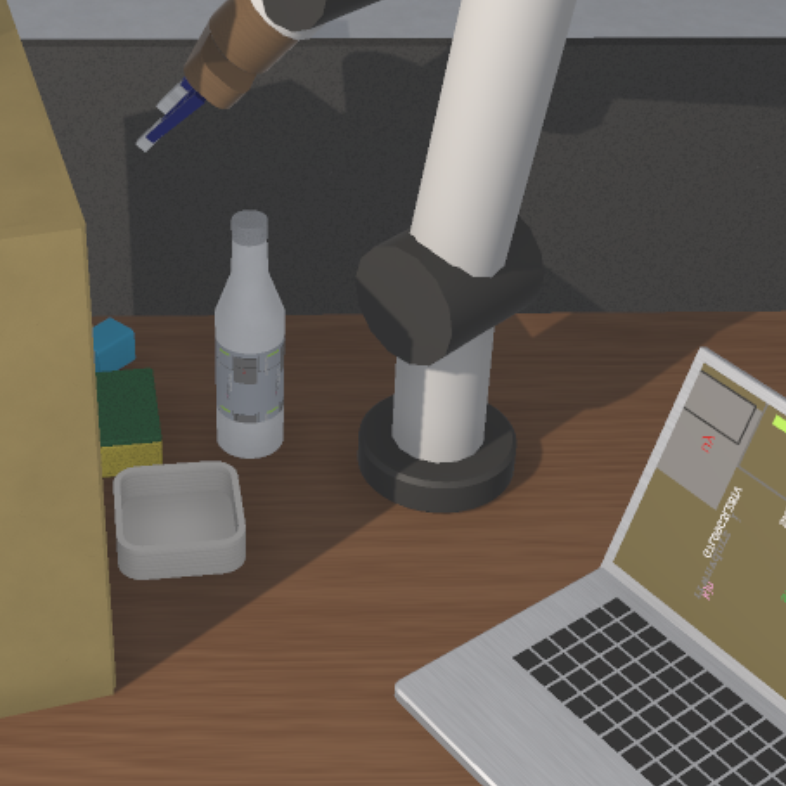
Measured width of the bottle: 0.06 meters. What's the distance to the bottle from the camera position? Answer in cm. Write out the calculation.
Physical size = 6.0 cm, as given
Edge pixels: (215, 334), (283, 334)
Size in the image = 283 - 215 = 68 px
Focal length: about 1650 px
Depth = focal length * physical size / size in the image = 1650 * 6.0 / 68 = 145.6 cm
